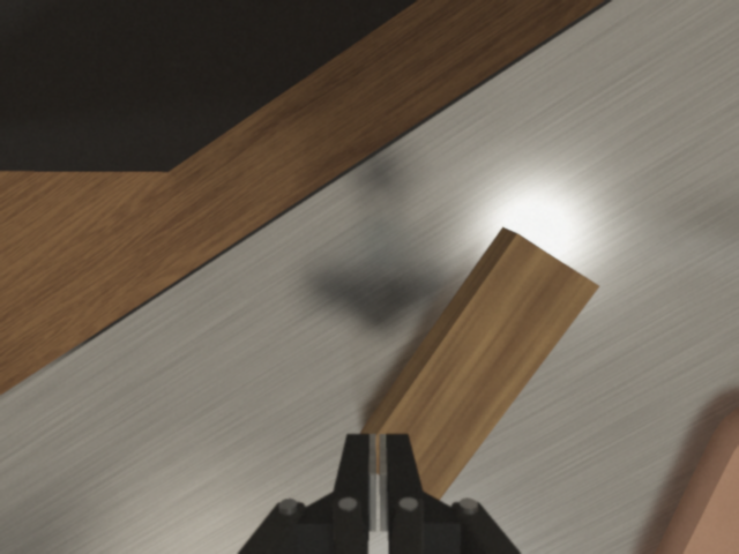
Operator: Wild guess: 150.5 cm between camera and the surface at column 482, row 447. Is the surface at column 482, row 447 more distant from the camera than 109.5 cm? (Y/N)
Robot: N.
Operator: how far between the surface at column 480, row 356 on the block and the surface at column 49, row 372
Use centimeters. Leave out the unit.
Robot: 21.5
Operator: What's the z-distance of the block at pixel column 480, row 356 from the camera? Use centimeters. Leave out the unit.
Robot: 22.4
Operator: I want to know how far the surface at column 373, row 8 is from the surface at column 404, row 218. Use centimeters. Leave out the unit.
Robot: 67
